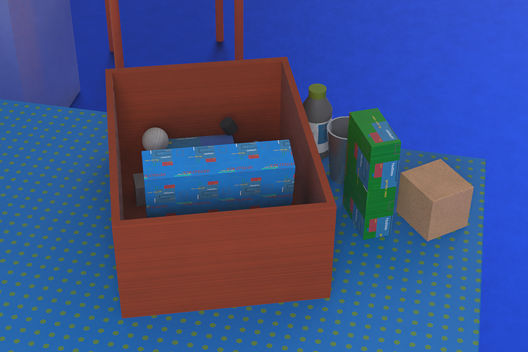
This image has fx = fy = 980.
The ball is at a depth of 5.1 ft.
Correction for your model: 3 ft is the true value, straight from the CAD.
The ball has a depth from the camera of 3 ft.
